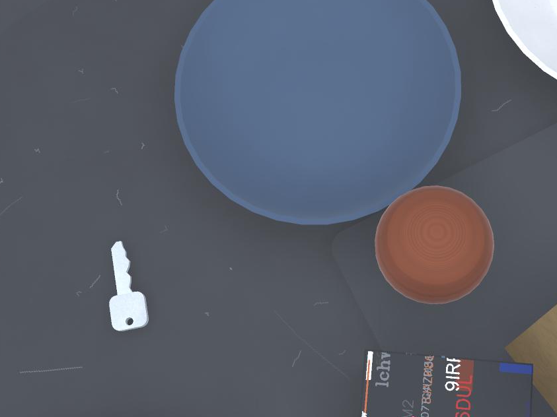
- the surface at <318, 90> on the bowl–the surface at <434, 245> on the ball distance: 12 cm
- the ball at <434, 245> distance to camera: 42 cm
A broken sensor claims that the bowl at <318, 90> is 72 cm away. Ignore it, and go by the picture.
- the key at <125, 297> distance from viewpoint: 49 cm
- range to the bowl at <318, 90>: 50 cm
